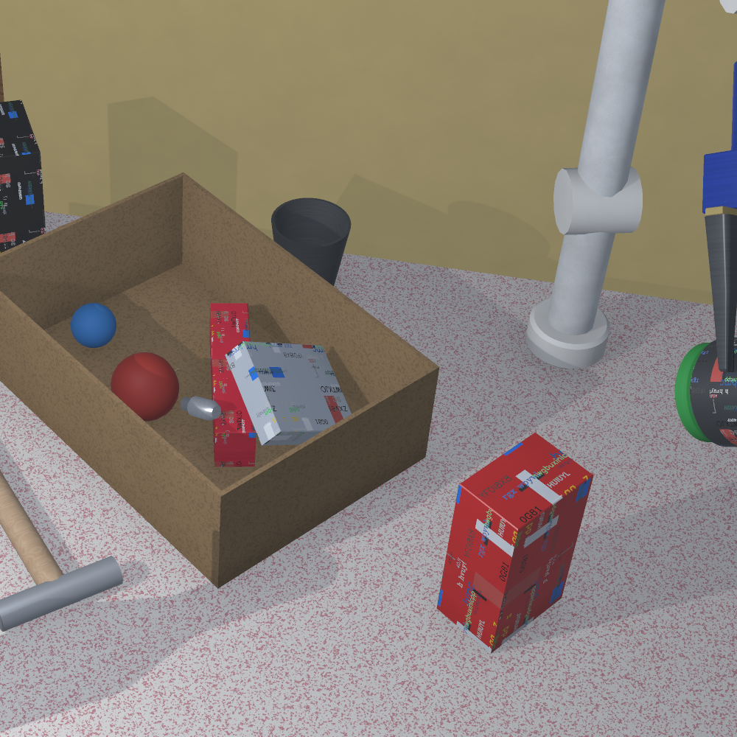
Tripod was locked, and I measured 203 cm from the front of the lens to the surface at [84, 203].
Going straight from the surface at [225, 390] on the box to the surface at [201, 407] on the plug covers 5 cm.
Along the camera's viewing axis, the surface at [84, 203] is 203 cm out.
